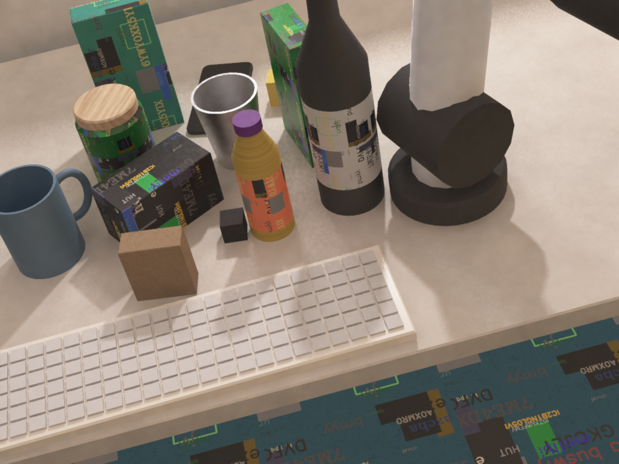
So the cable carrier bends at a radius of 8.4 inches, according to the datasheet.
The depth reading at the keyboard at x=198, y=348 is 37.2 inches.
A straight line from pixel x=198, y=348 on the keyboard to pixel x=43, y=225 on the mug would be 9.2 inches long.
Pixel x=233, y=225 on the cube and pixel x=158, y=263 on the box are 4.2 inches apart.
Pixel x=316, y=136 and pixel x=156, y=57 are 11.2 inches apart.
